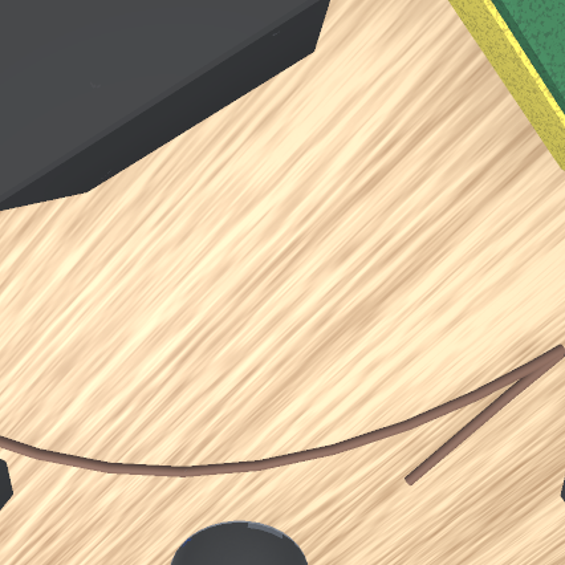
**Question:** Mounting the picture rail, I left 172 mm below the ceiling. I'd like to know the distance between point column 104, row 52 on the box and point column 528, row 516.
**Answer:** 201 mm

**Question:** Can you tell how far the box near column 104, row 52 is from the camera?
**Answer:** 84 mm

